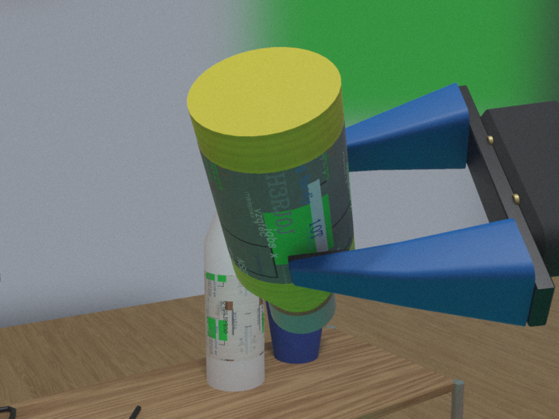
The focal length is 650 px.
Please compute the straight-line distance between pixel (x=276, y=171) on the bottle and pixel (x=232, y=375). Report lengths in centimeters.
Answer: about 64.5 cm
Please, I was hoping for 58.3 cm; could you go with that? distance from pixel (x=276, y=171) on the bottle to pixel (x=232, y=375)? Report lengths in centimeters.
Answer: about 64.5 cm
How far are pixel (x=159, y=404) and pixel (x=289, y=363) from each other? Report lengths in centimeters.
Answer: about 20.3 cm
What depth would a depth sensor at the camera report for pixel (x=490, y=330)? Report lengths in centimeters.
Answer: about 378.8 cm
